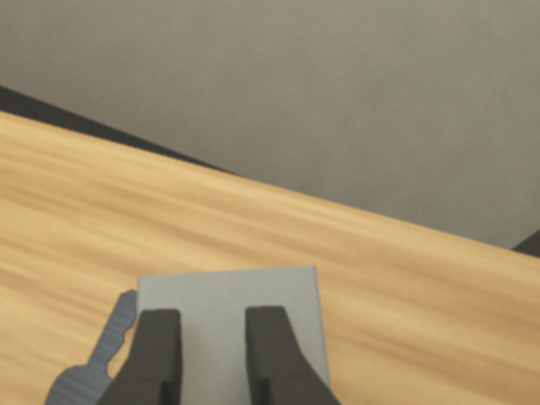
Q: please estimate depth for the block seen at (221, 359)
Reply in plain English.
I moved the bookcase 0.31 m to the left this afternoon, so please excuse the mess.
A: Measured from the camera, the block seen at (221, 359) is 0.124 m away.
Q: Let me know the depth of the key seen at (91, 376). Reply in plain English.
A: The camera is separated from the key seen at (91, 376) by 0.162 m.
